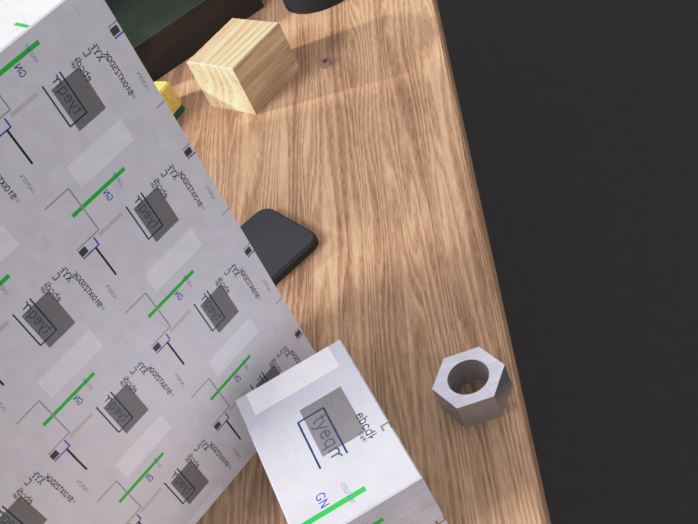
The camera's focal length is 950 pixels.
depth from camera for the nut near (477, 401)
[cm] approx. 54cm
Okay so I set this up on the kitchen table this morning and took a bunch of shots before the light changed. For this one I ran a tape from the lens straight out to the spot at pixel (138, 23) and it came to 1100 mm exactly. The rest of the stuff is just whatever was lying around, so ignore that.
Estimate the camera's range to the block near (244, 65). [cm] approx. 85.5cm
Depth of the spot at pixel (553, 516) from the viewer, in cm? approx. 123.9cm
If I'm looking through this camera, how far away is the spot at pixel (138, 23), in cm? 110cm
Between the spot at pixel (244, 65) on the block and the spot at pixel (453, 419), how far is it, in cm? approx. 42.3cm
